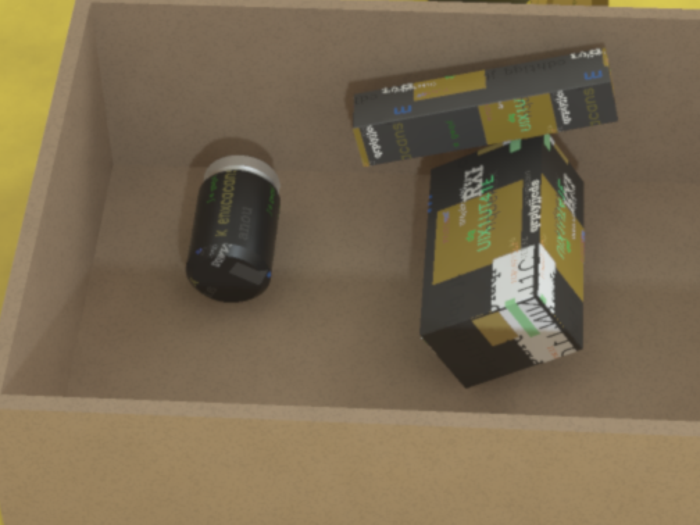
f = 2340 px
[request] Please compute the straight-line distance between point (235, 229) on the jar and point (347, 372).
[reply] 0.4 ft
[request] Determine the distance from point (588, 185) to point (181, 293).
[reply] 1.1 ft
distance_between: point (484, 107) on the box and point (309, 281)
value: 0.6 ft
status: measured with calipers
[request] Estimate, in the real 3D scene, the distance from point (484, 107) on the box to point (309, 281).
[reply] 0.6 ft
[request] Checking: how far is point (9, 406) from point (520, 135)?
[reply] 1.4 ft
